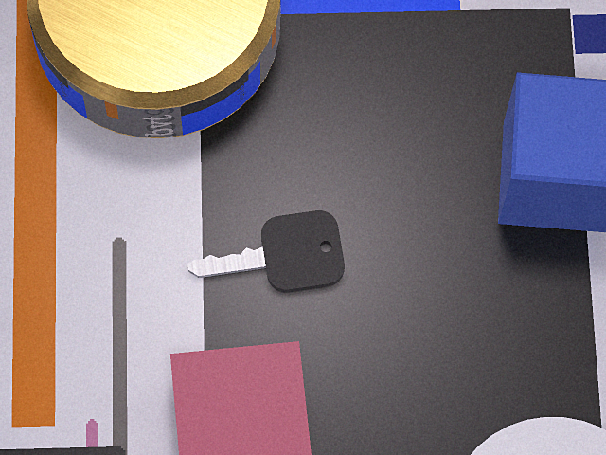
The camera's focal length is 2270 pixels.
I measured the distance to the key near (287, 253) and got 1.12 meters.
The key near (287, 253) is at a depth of 1.12 meters.
